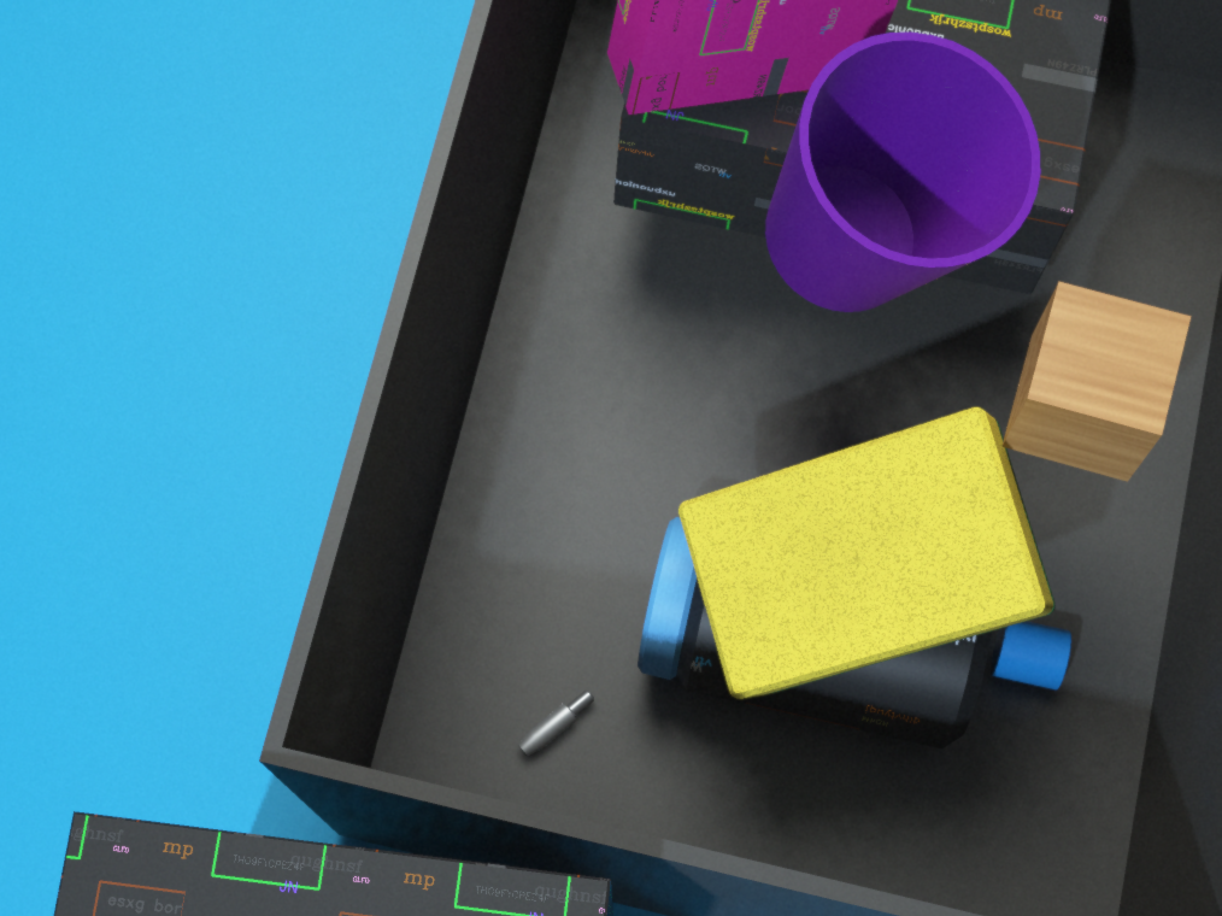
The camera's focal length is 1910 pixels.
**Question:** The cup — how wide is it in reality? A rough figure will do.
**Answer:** about 0.09m

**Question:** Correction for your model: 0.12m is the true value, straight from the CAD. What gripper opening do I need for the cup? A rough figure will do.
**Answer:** 0.12m

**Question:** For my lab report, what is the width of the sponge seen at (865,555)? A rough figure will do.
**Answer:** about 0.09m

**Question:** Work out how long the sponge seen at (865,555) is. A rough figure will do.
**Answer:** about 0.14m

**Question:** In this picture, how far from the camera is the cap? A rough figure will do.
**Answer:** about 0.93m

